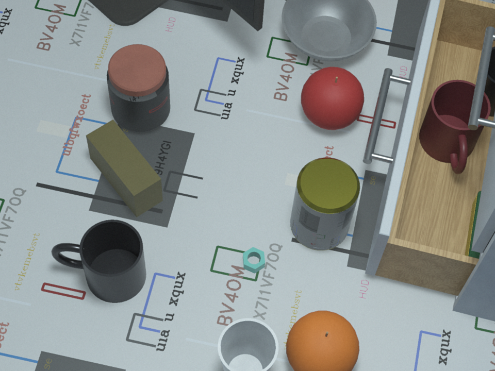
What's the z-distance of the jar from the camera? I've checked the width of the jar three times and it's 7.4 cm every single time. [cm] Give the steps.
Real span = 7.4 cm (as stated)
Opposite edges: (108, 89), (169, 86)
Span in pixels = √((169 − 108)² + (89 − 86)²) = 61 px
Focal length ≈ 1020 px
Distance = focal length × real span ÷ span in pixels = 1020 × 7.4 ÷ 61 = 123.7 cm
